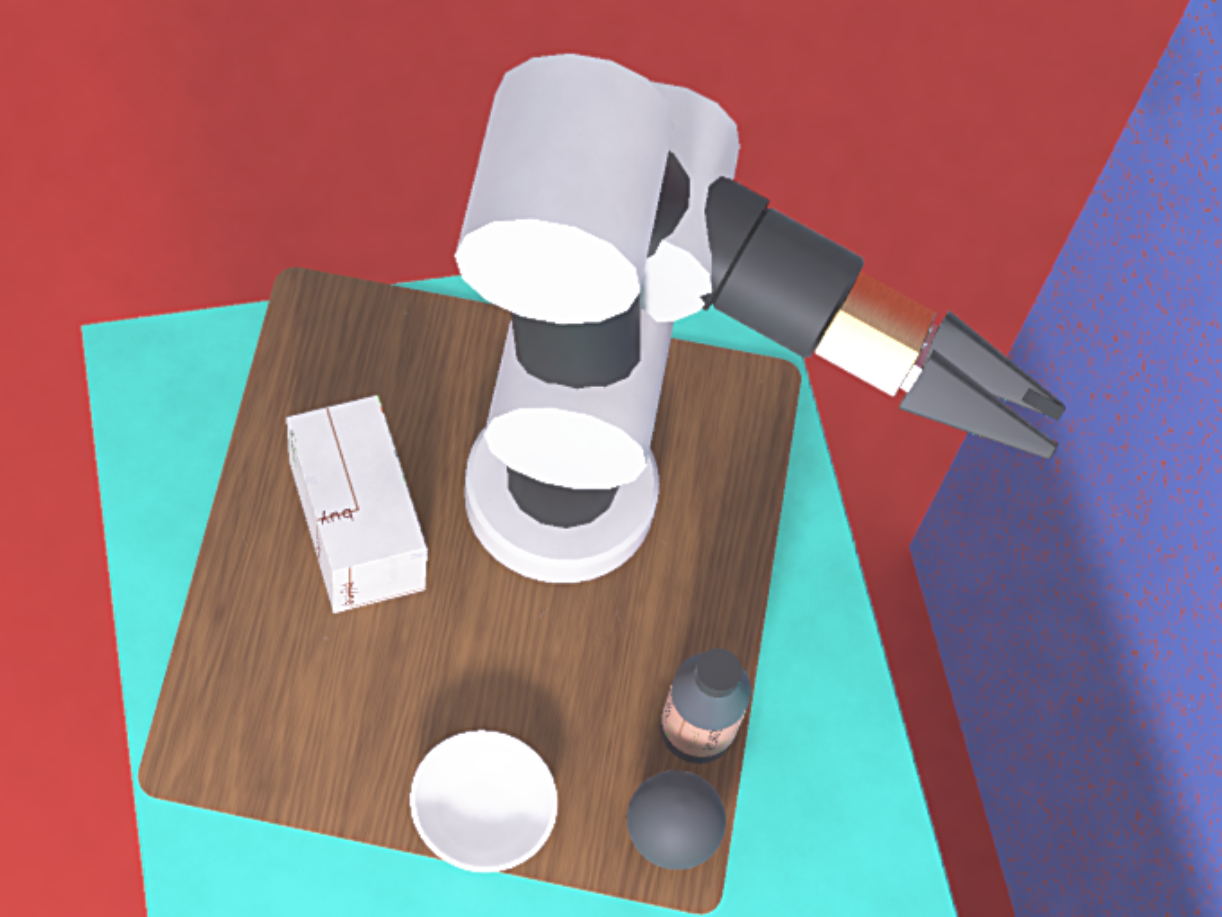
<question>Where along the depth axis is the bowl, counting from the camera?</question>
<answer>Relative to the camera, the bowl sits at a depth of 1.57m.</answer>
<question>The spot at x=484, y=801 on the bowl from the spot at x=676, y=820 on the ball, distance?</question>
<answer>Taking depth into account, the spot at x=484, y=801 on the bowl and the spot at x=676, y=820 on the ball are 0.14m apart.</answer>
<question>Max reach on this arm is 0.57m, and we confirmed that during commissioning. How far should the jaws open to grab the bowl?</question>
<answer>In reality, the bowl is 0.1m wide.</answer>
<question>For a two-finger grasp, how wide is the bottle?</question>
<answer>Width-wise, the bottle comes in at 0.05m.</answer>
